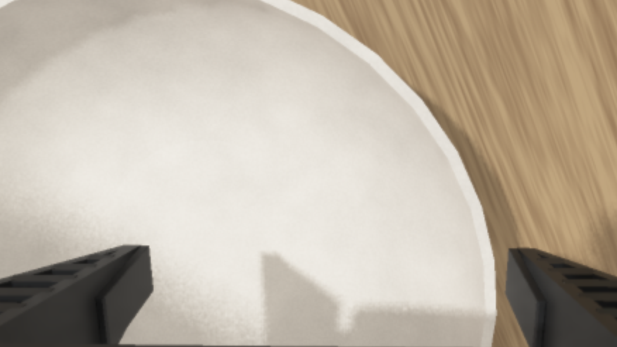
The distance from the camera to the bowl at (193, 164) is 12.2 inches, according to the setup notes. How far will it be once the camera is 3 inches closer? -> 9.2 inches
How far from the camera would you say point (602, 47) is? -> 10.9 inches
